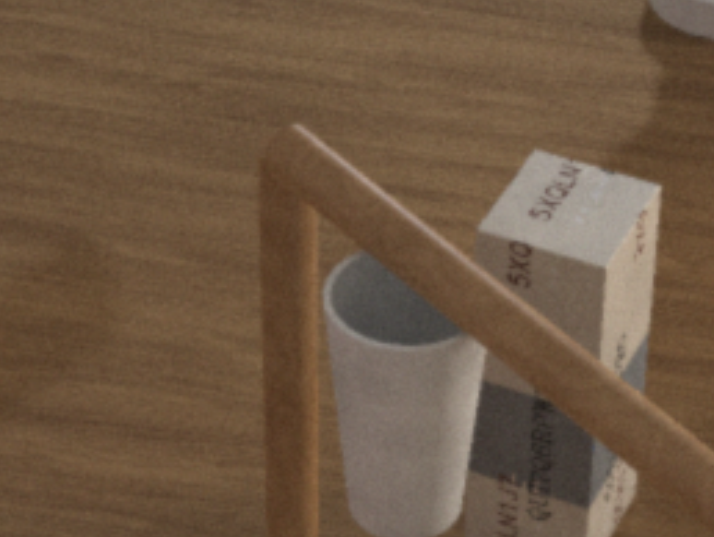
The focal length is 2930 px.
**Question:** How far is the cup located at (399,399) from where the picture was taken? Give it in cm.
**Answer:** 114.9 cm.

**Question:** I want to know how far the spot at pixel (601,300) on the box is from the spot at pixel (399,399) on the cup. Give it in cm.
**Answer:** 27.8 cm.

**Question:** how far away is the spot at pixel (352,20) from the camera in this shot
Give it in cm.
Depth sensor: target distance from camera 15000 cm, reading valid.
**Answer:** About 192.7 cm, going by the photo. Is 15000 cm a typo?

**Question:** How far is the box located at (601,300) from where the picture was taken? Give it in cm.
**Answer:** 140.5 cm.

